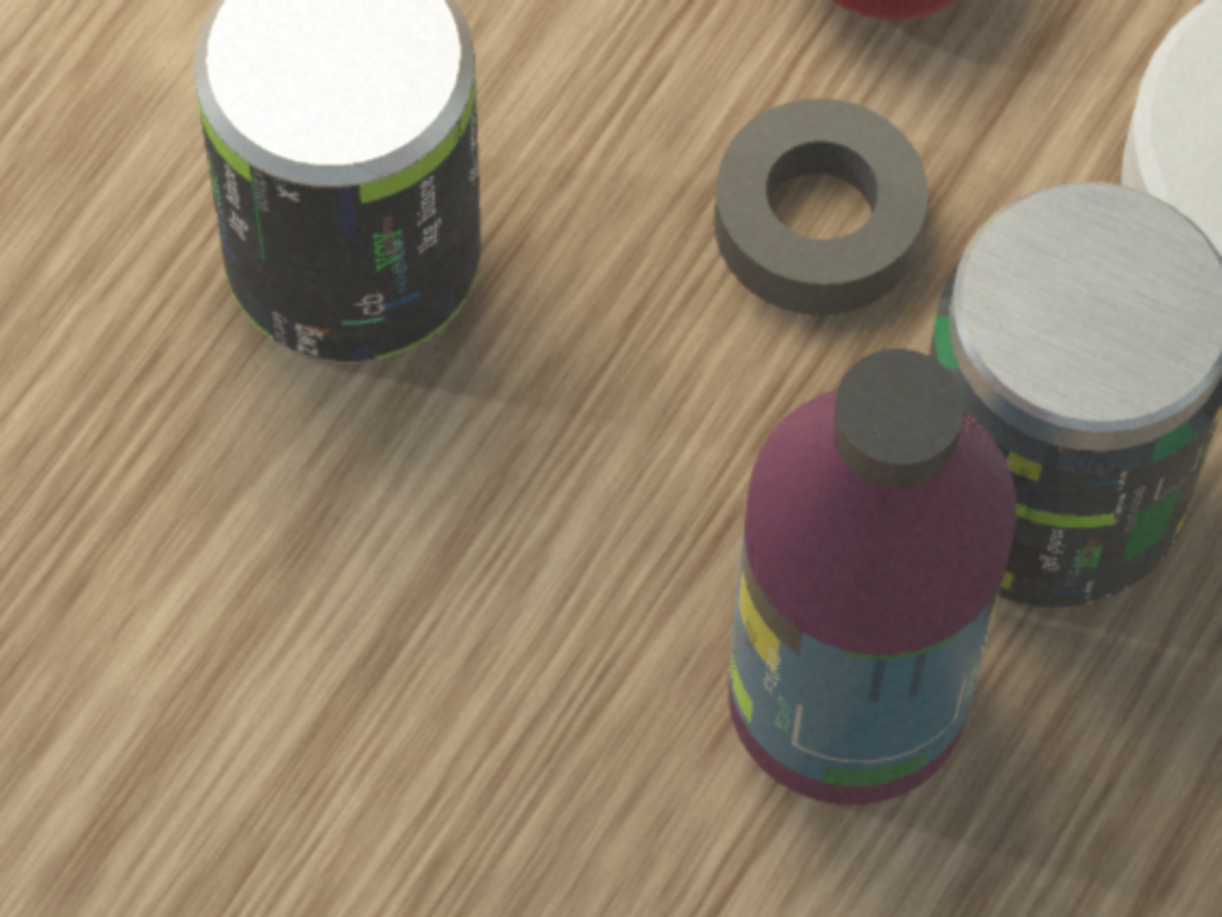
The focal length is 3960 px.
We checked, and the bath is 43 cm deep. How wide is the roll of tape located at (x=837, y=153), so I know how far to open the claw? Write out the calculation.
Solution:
Distance from the camera ≈ 112.2 cm
Edge pixels: (715, 206), (926, 206)
Apparent size = 926 - 715 = 211 px
Actual size = distance from the camera × apparent size / focal length = 112.2 × 211 / 3960 = 6.0 cm
